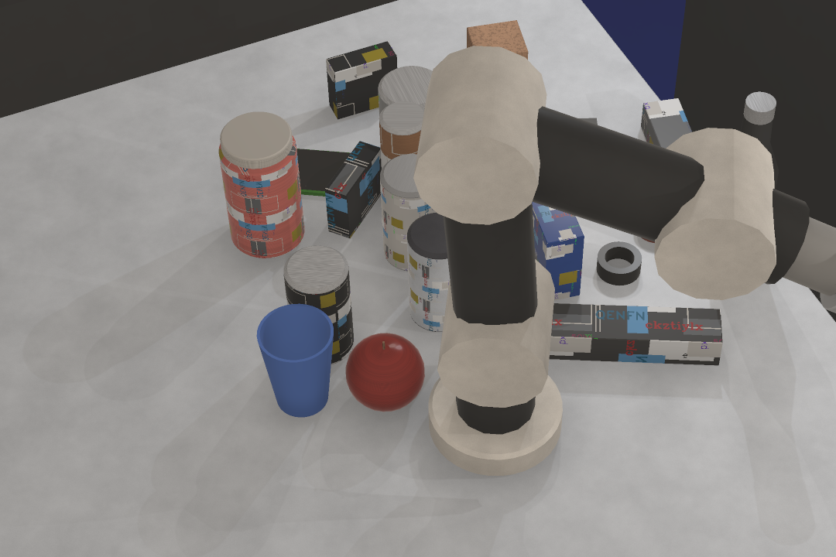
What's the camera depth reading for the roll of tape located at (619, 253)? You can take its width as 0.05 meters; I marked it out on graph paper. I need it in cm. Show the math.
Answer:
True size ≈ 5.0 cm (given)
Edge pixels: (597, 263), (641, 263)
Apparent size = 641 - 597 = 44 px
Focal length ≈ 1740 px
Distance = focal length * true size / apparent size = 1740 * 5.0 / 44 = 197.7 cm
